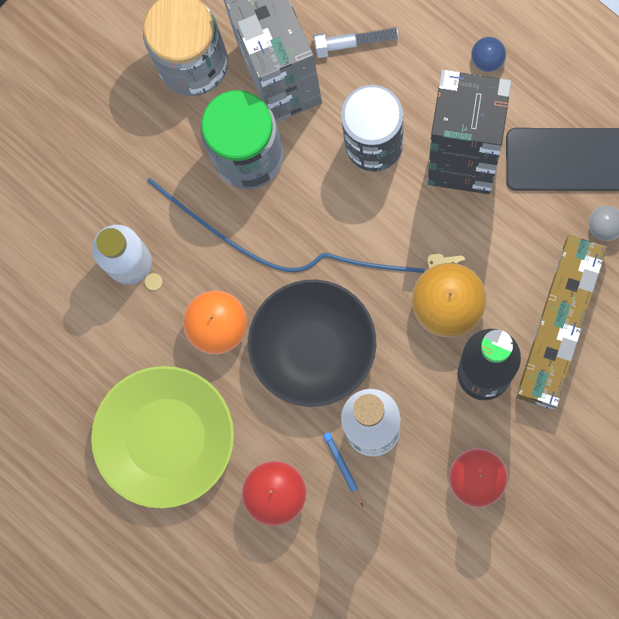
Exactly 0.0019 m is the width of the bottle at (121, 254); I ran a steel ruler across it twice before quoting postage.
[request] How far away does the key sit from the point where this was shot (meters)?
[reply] ~1.7 m.
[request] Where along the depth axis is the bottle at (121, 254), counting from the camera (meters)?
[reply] ~1.6 m.
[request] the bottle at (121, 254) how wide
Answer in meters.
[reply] It looks closer to 0.05 m, so I'd double-check that 0.0019 m.
